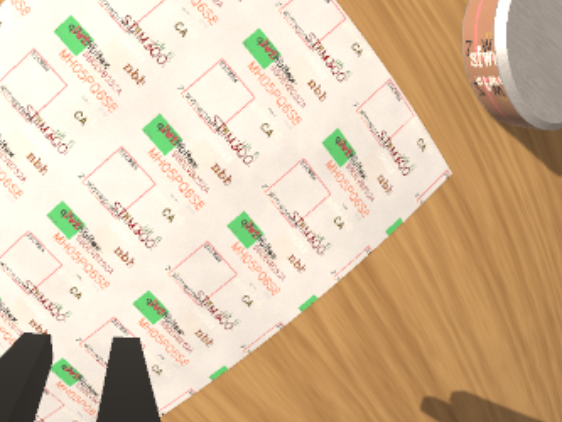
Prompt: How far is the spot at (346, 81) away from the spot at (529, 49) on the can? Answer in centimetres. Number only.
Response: 10

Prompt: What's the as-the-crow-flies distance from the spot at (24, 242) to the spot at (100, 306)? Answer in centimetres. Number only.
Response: 5

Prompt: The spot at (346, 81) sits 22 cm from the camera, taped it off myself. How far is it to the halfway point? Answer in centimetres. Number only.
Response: 11

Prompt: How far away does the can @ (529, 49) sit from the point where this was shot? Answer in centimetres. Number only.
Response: 21

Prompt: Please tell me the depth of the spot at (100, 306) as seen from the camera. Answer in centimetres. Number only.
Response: 21

